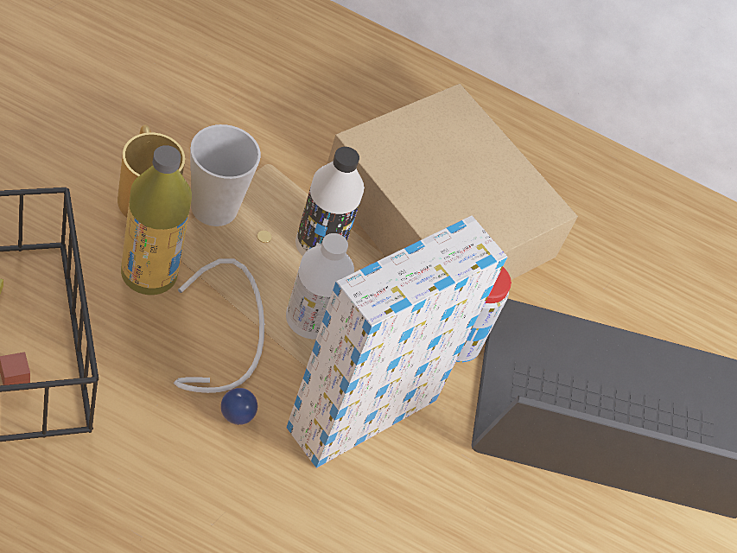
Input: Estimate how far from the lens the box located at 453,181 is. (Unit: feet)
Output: Its depth is about 5.9 feet.
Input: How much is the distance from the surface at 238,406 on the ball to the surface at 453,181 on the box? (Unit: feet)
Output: About 1.4 feet, straight-line.
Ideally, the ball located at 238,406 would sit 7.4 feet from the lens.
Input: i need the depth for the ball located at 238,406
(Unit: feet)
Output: I'd say 5.3 feet.
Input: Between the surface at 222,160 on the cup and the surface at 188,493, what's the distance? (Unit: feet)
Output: Estimated: 1.5 feet.
